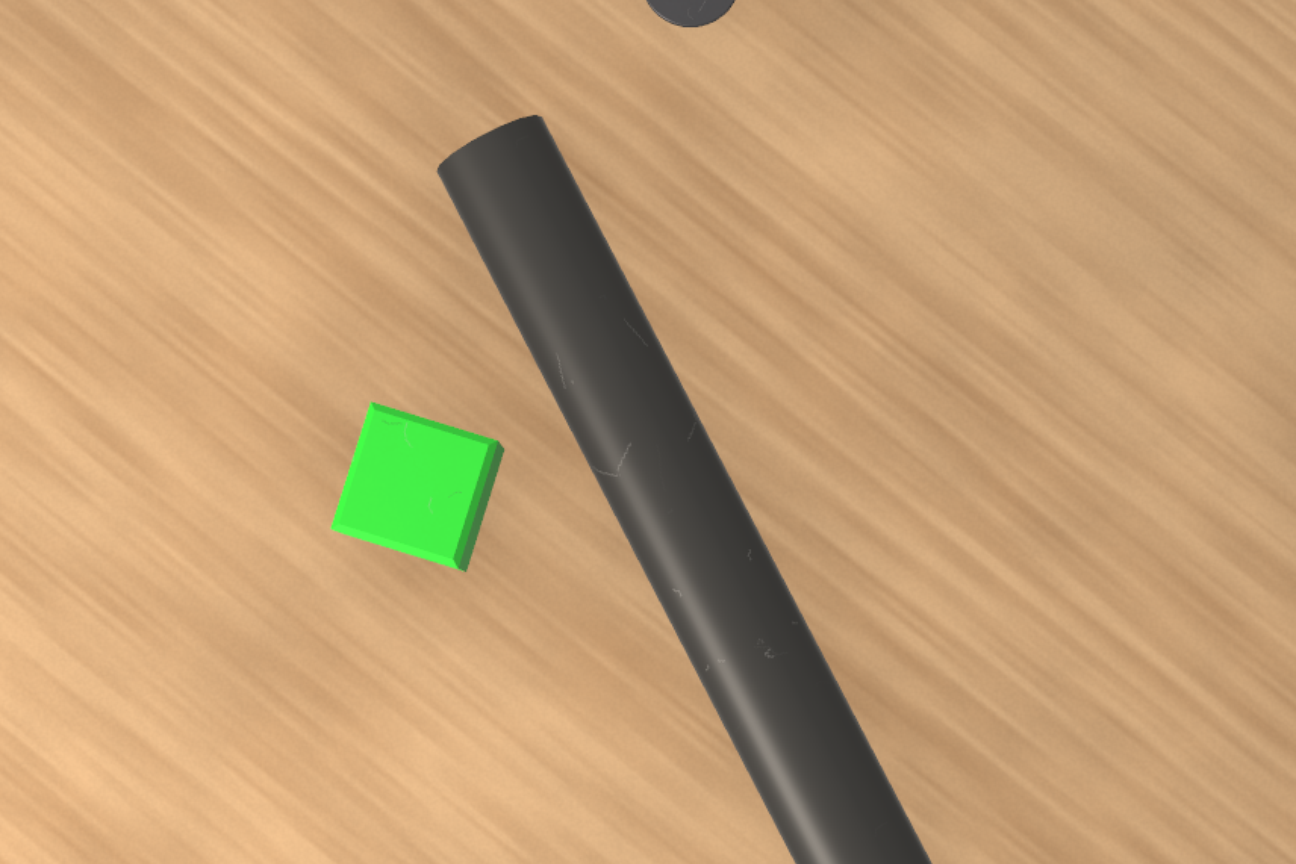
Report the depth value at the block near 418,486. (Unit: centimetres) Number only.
57

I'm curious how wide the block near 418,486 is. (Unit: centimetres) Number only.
2.8

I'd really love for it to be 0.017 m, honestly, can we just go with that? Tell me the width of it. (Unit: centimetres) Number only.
2.8

